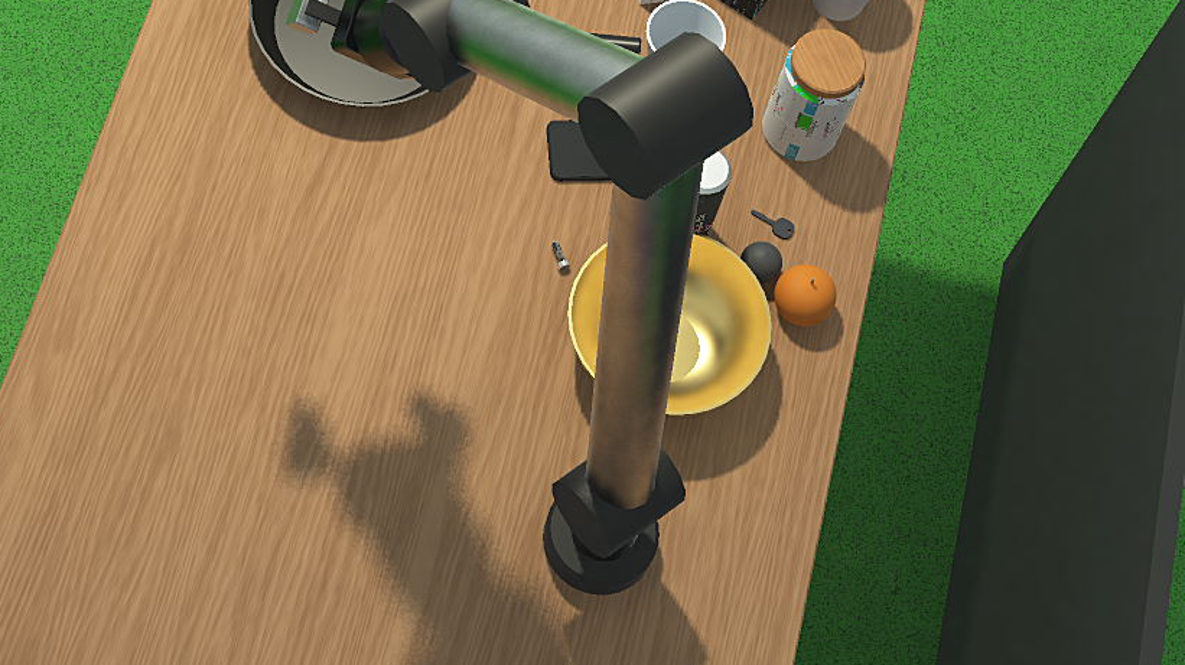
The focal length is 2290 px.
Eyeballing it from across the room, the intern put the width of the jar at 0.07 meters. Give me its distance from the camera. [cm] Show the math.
Physical size ~ 7.7 cm
Edge pixels: (778, 78), (849, 110)
Size in the image = sqrt((849 - 778)**2 + (110 - 78)**2) = 78 px
Depth = focal length * physical size / size in the image = 2290 * 7.7 / 78 = 226.1 cm
